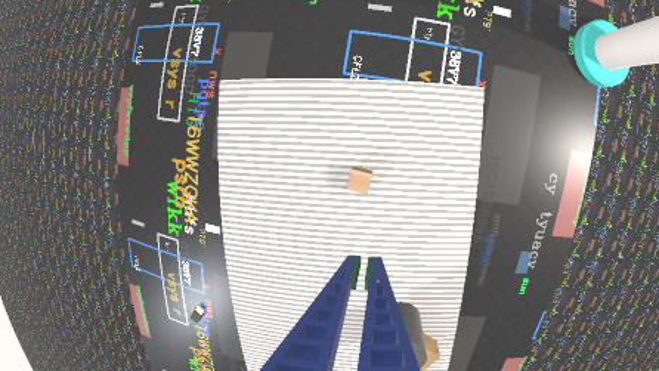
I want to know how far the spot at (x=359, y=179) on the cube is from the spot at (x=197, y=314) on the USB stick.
343 millimeters.
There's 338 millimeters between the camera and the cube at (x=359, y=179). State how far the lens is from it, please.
338 millimeters.
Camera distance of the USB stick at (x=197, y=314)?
446 millimeters.
